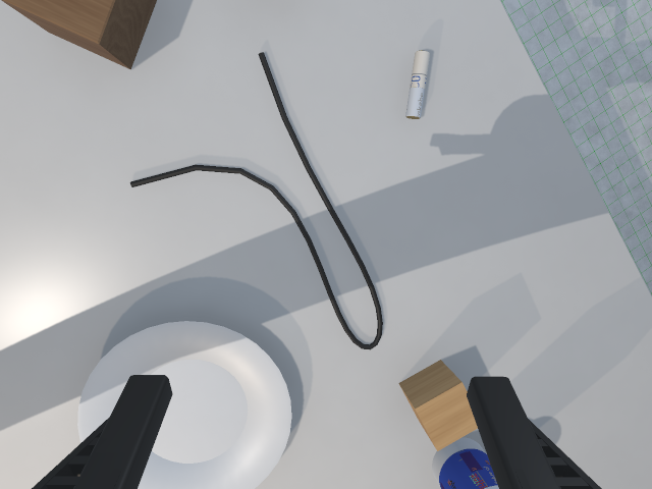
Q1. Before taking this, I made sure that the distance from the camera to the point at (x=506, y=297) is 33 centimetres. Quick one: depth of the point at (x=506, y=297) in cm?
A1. 33

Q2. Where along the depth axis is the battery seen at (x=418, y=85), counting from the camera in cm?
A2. 28.7

